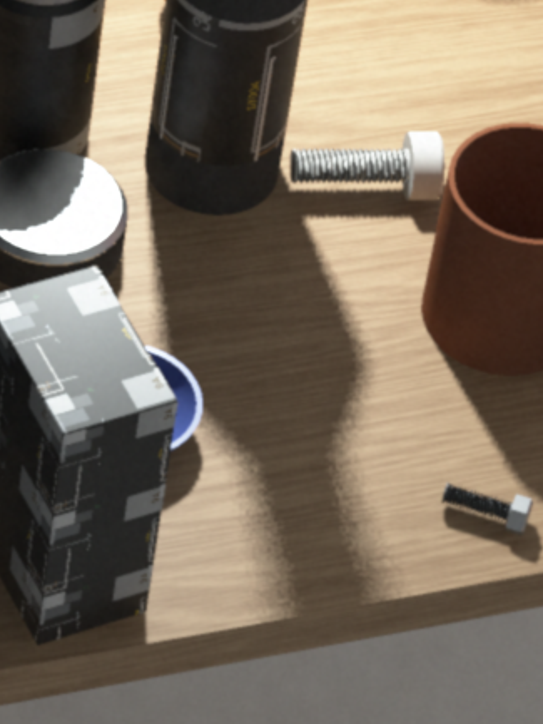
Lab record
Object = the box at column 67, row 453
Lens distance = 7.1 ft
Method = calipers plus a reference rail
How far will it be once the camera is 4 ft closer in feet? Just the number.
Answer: 3.1
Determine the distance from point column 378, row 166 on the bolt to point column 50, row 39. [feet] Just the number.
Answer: 0.6
